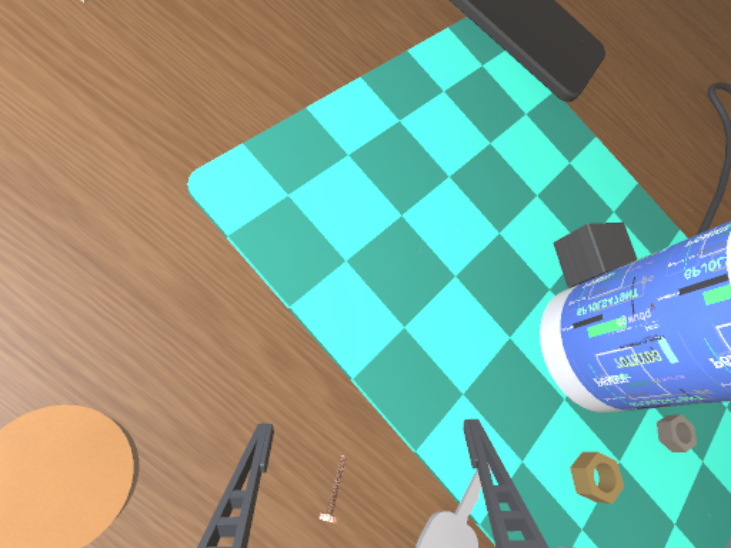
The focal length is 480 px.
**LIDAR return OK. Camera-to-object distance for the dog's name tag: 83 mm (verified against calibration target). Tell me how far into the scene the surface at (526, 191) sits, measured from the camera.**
Roughly 275 mm

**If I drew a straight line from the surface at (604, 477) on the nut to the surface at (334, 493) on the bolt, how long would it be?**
Roughly 131 mm

